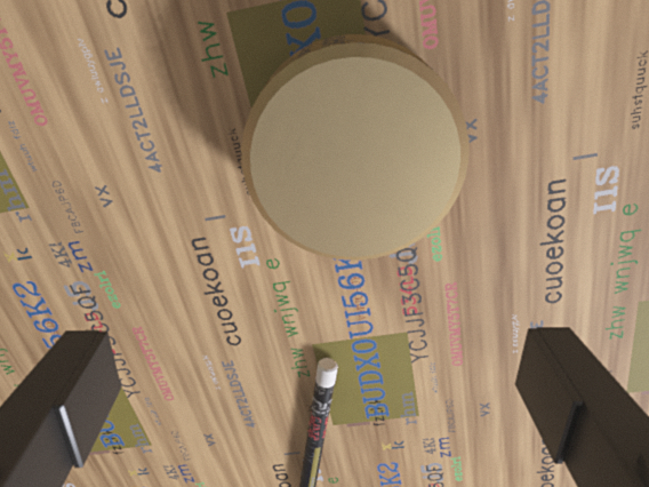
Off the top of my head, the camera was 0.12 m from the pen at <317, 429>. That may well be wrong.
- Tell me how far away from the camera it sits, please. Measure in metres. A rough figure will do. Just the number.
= 0.28
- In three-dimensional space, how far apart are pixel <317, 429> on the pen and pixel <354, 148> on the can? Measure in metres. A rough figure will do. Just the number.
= 0.18
